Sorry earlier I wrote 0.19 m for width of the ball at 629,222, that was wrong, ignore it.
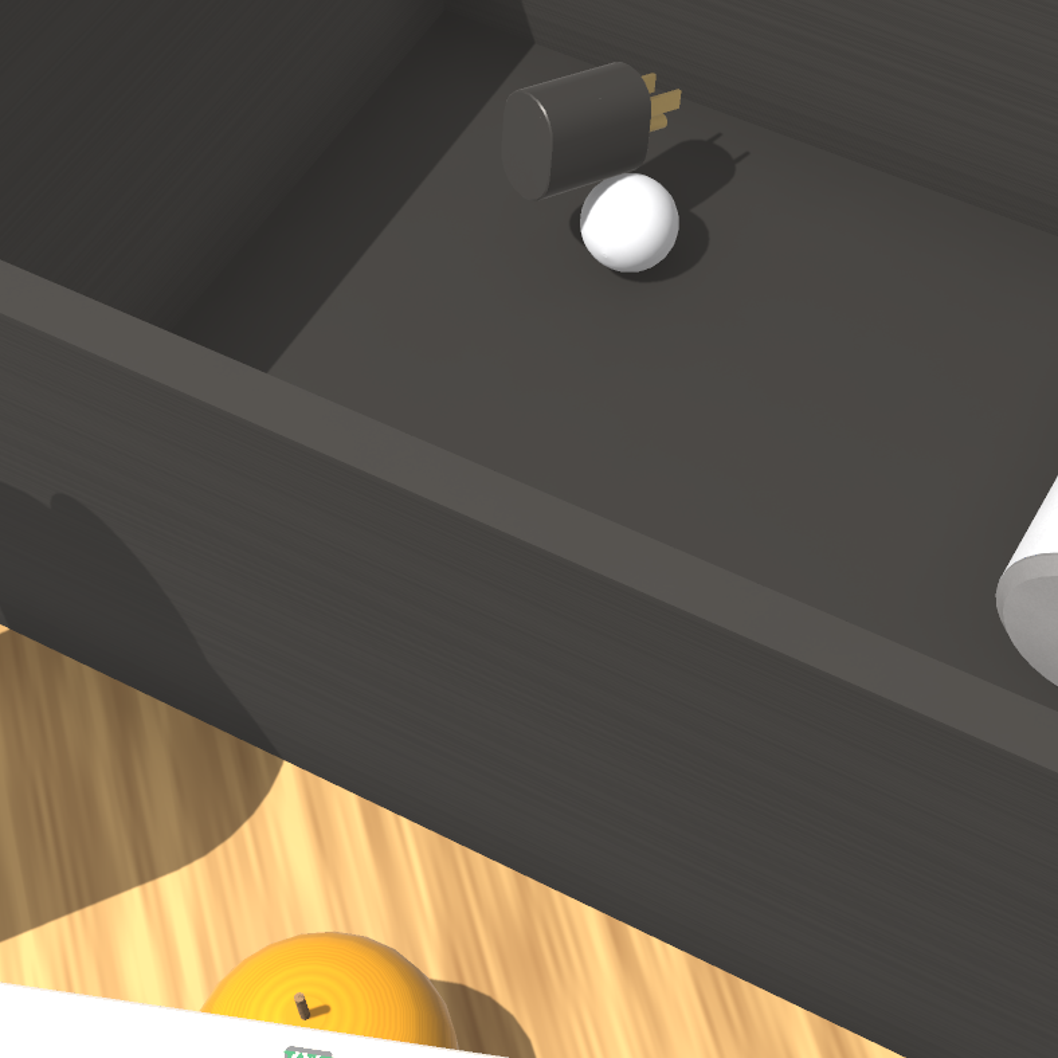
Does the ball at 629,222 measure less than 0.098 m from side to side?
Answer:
Yes
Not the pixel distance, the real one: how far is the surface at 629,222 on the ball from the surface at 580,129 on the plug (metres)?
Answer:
0.036 m
